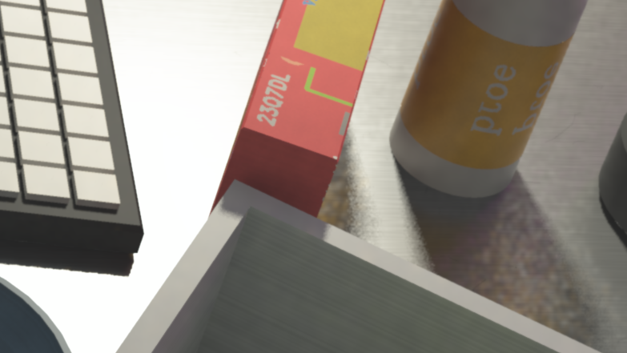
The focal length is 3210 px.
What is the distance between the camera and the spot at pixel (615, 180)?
approximately 50.3 in
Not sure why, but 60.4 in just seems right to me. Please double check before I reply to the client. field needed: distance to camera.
approximately 50.3 in
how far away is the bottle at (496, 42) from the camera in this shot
approximately 48.1 in
